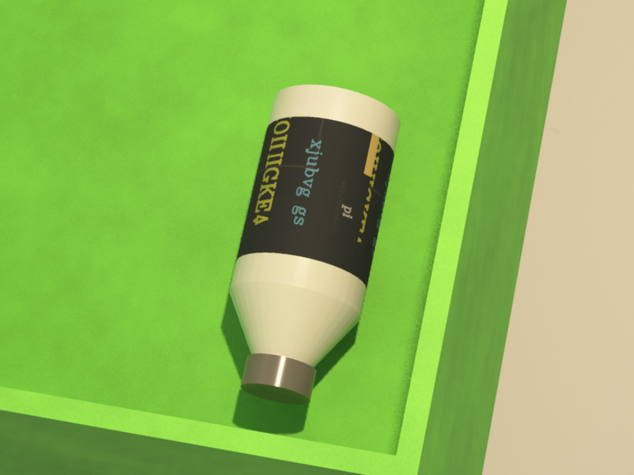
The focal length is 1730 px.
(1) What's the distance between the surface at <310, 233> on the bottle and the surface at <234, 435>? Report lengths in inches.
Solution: 8 inches.
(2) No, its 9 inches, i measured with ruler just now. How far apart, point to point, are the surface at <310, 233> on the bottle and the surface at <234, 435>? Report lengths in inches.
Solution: 9 inches.
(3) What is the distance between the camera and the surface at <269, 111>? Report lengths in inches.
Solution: 35.8 inches.
